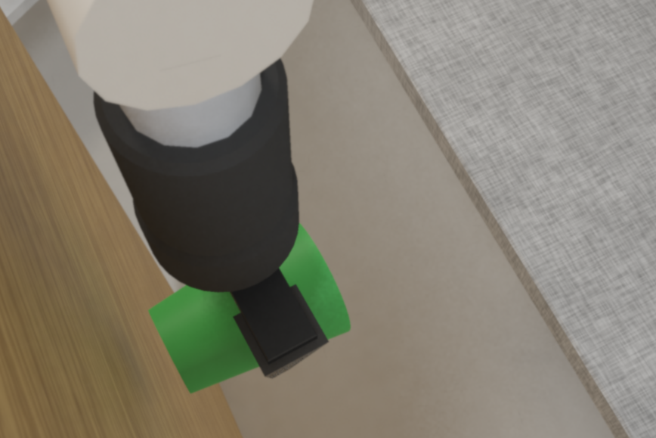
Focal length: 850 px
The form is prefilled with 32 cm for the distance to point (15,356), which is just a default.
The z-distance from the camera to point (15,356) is 25 cm.
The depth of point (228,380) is 138 cm.
